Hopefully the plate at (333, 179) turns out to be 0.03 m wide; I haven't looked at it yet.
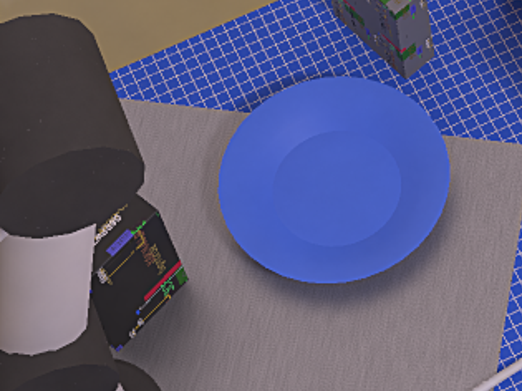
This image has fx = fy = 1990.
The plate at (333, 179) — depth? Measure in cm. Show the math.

Actual span ≈ 15.8 cm
Endpoints: (219, 179), (449, 179)
Span in pixels = 449 - 219 = 230 px
Depth = focal length × actual span / span in pixels = 1990 × 15.8 / 230 = 136.7 cm
